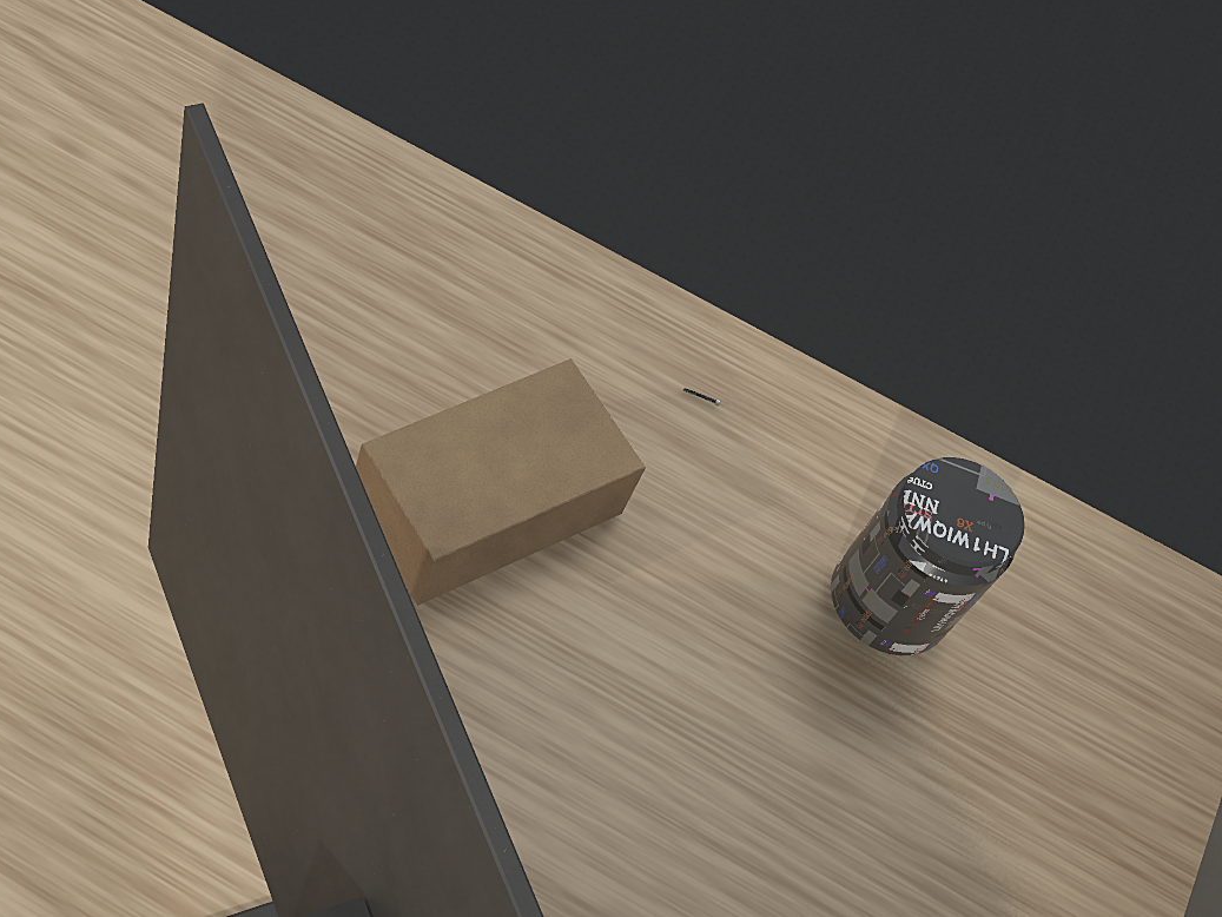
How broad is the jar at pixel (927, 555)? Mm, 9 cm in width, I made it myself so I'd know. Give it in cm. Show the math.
Physical size = 9.0 cm (from the question)
There's nothing to calculate: the width is 9.0 cm.
